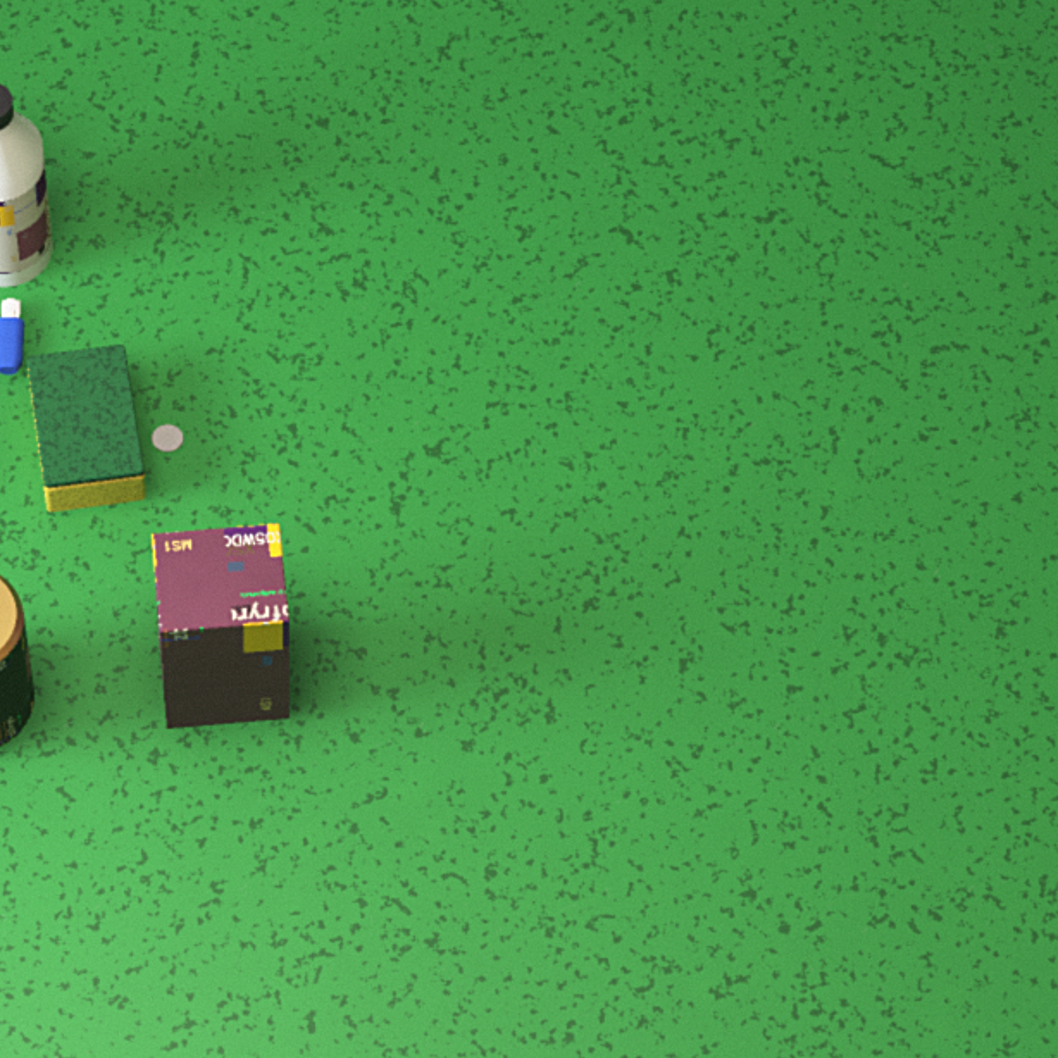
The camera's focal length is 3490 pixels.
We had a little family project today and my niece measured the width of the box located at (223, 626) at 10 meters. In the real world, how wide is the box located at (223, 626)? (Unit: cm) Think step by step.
10 meters can't be right, so I'll go by the picture.
Distance from the camera ~ 202.0 cm
Opposite edges: (160, 631), (288, 620)
Span in pixels = sqrt((288 - 160)**2 + (631 - 620)**2) = 128 px
Real span = distance from the camera * span in pixels / focal length = 202.0 * 128 / 3490 = 7.4 cm
